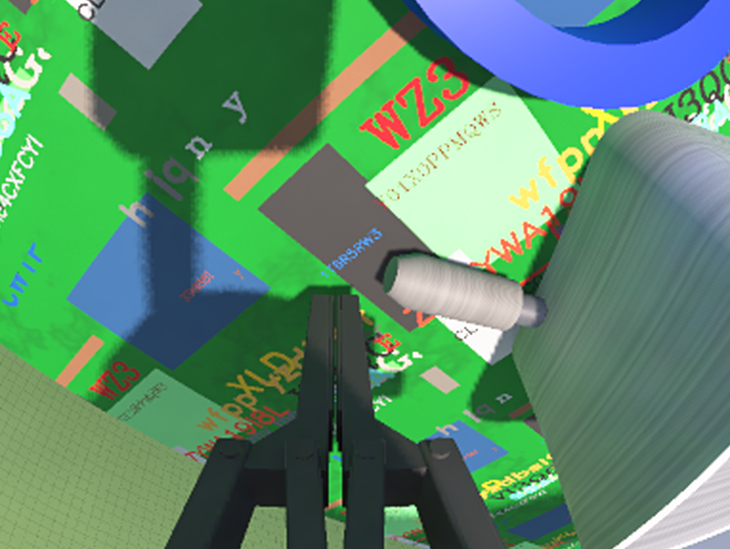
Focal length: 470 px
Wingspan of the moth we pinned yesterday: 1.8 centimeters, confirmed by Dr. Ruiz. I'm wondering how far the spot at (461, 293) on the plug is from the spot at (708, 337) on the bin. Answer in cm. 6.9
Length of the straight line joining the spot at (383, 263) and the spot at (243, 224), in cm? 4.3
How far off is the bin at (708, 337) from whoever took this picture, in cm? 8
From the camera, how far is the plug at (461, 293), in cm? 13.3
